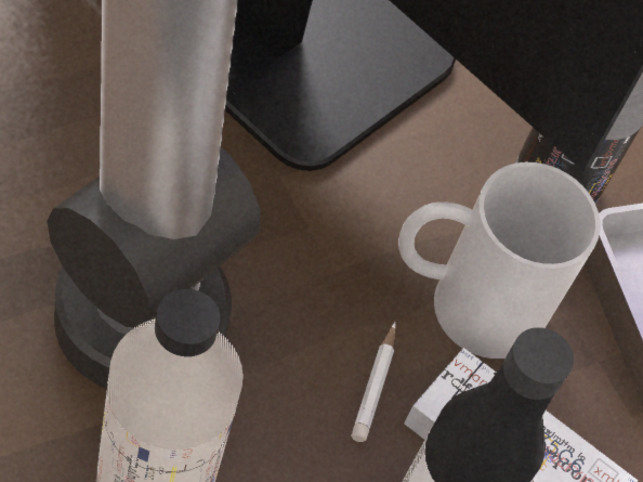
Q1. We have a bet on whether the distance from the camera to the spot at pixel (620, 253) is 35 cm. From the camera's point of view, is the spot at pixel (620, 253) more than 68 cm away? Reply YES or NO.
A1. YES

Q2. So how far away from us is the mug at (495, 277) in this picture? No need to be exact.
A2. 91 cm

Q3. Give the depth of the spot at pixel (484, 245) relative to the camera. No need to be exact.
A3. 90 cm

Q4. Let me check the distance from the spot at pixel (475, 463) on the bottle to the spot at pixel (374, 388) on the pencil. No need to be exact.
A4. 18 cm

